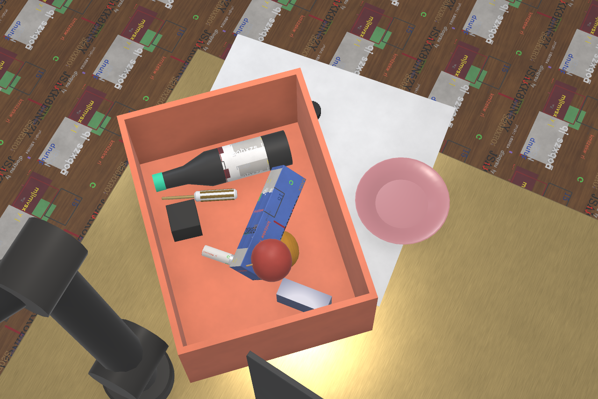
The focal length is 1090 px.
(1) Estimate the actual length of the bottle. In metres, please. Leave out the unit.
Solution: 0.23
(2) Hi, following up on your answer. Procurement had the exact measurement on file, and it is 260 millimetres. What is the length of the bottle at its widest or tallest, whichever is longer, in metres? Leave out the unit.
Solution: 0.26
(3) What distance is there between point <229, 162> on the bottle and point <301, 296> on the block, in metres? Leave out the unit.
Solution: 0.29
